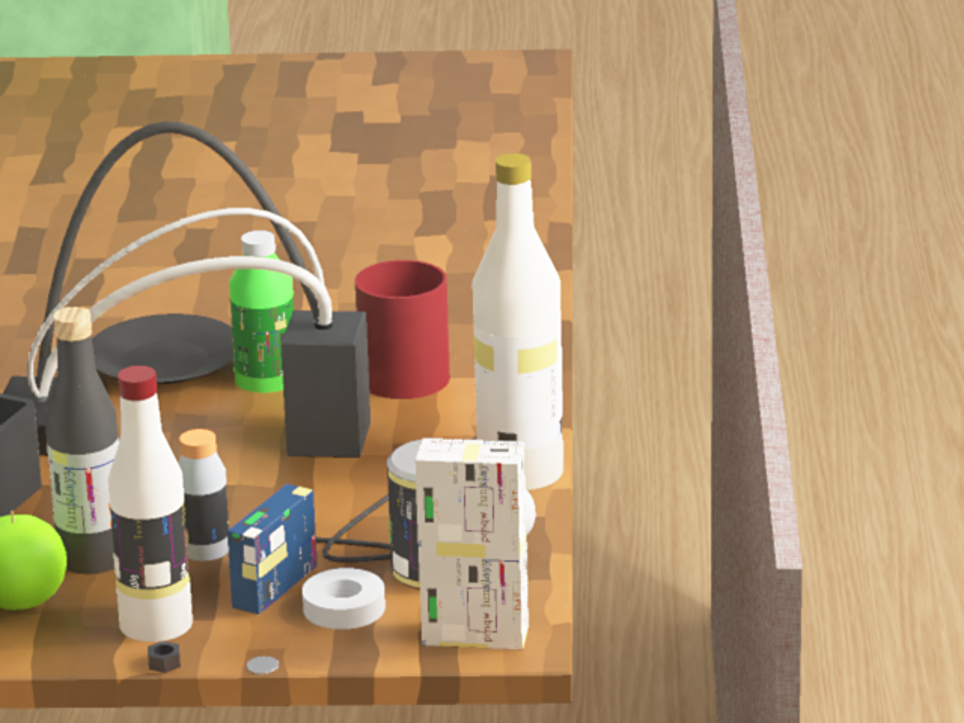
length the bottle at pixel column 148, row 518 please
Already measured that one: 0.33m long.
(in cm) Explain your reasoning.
Physical size ≈ 33.0 cm, as given
No estimate is needed, so the answer is 33.0 cm.
